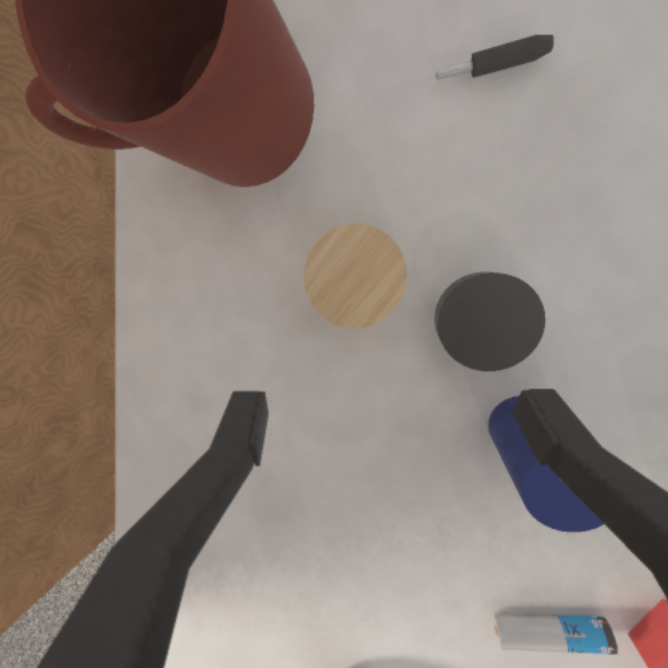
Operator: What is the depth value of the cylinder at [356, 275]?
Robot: In camera coordinates, the cylinder at [356, 275] has a depth of 18.7cm.
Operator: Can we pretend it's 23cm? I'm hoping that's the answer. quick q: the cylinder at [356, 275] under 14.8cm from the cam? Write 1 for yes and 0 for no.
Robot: 0
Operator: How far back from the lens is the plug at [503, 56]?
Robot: Seen from the camera, the plug at [503, 56] lies at a depth of 18cm.
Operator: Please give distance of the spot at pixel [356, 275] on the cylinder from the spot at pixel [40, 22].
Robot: The 3D distance between the spot at pixel [356, 275] on the cylinder and the spot at pixel [40, 22] comes to 16cm.
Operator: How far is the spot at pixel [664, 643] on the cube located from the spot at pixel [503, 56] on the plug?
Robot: The spot at pixel [664, 643] on the cube and the spot at pixel [503, 56] on the plug are 33.2cm apart.
